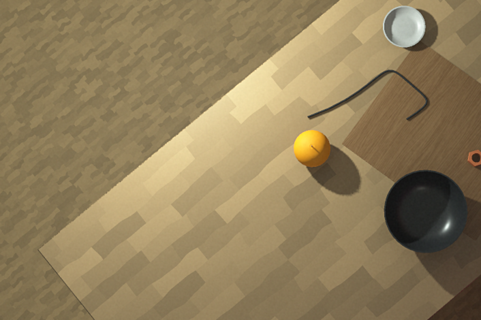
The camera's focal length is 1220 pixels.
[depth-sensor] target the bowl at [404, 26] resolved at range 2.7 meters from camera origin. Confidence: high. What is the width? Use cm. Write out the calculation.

Depth ≈ 270.0 cm (as stated)
Edge pixels: (389, 11), (418, 41)
Size in the image = √((418 - 389)² + (41 - 11)²) = 42 px
Real size = depth · size in the image / focal length = 270.0 · 42 / 1220 = 9.3 cm
